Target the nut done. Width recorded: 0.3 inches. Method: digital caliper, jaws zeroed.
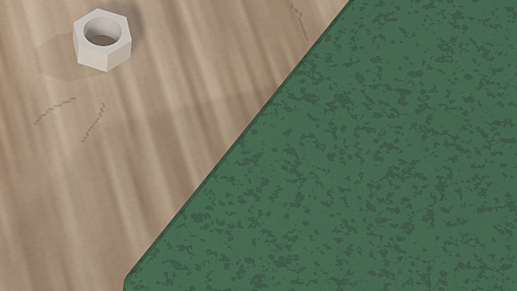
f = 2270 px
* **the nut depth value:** 12 inches
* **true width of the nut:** 0.3 inches
